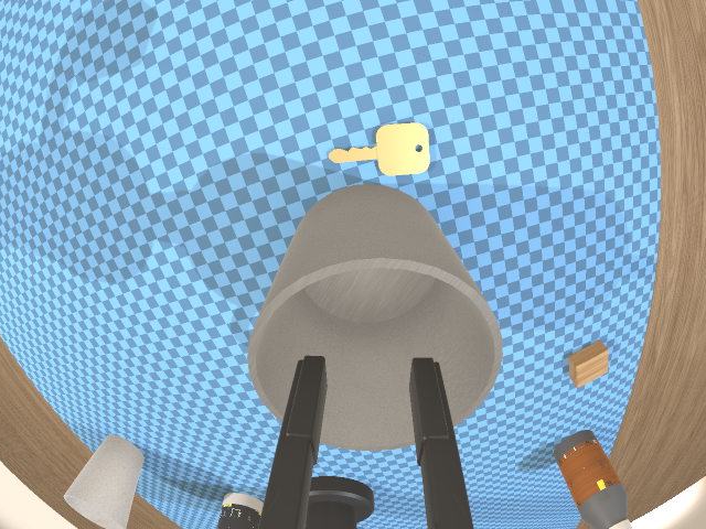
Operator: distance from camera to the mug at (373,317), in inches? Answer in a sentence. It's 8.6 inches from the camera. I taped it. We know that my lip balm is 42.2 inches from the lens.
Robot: Measured from the camera, the mug at (373,317) is 8.6 inches away.
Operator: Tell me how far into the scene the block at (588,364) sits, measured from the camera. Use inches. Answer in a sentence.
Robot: In camera coordinates, the block at (588,364) has a depth of 8.9 inches.
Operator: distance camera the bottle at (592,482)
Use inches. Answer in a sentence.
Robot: Seen from the camera, the bottle at (592,482) lies at a depth of 9.2 inches.
